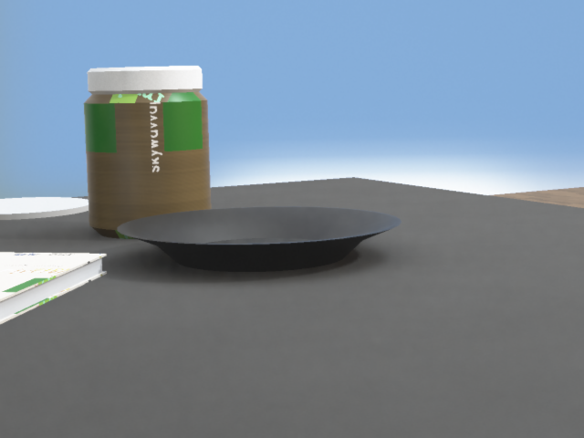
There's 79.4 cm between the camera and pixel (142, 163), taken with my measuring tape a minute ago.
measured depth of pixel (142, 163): 79.4 cm.
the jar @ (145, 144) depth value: 79.3 cm.
